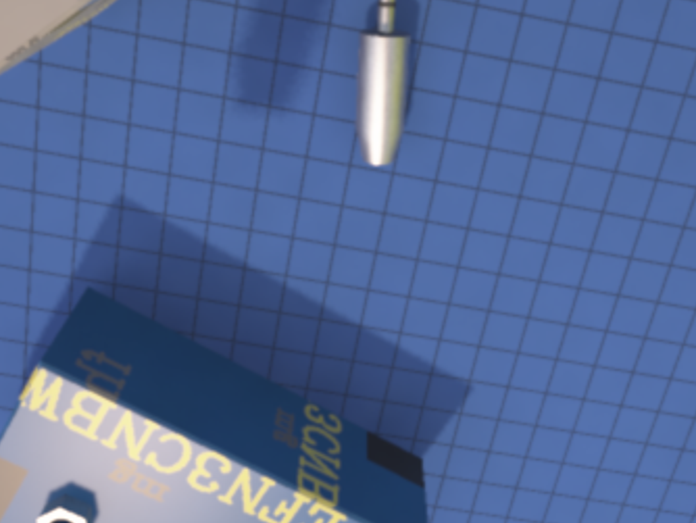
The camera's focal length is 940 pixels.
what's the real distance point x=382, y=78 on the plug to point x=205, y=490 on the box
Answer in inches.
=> Approximately 3.7 in.
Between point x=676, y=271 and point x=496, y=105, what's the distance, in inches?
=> Approximately 2.3 in.
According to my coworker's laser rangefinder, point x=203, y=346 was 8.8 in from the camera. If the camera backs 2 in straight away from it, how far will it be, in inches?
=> 10.8 in.
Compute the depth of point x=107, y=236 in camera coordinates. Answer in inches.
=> Approximately 8.4 in.
